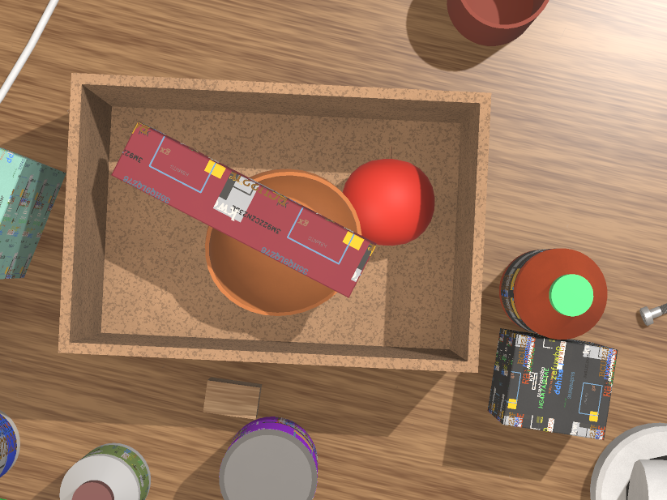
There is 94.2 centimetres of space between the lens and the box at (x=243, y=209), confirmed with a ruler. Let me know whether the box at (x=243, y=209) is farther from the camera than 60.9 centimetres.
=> Yep
